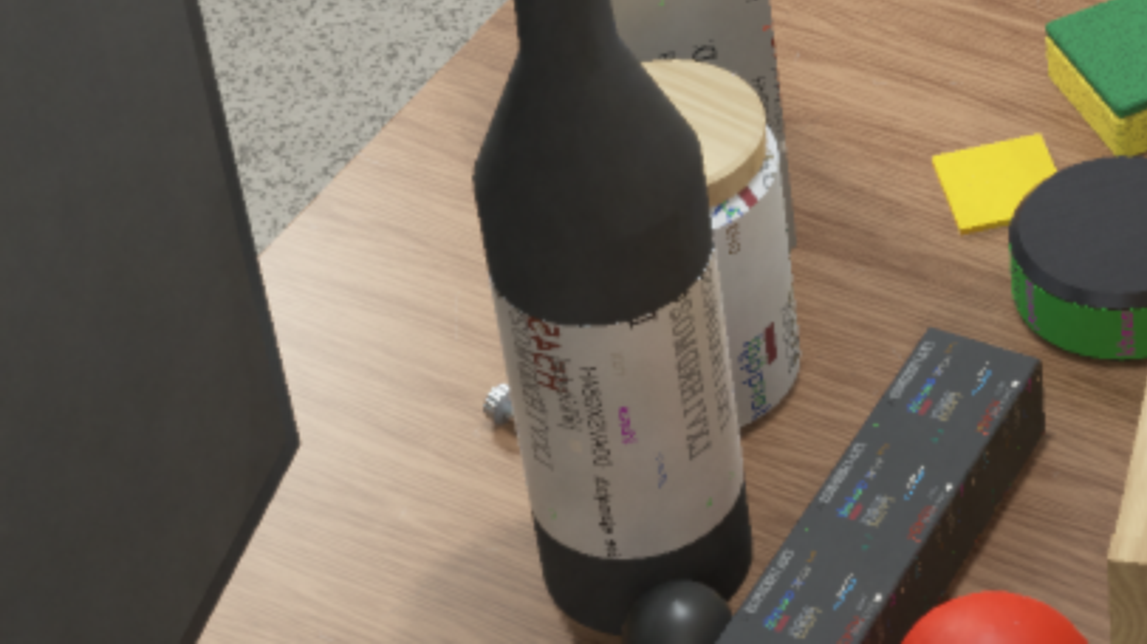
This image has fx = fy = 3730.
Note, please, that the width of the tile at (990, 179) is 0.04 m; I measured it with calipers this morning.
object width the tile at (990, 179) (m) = 0.04
